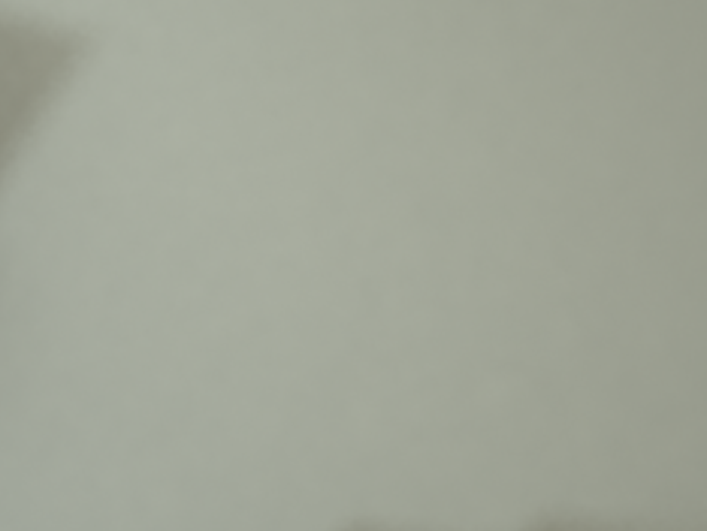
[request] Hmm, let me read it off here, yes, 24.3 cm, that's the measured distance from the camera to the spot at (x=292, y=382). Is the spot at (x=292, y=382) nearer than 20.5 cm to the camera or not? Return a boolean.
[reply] false
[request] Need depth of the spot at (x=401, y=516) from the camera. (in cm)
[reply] 22.4 cm from the camera.
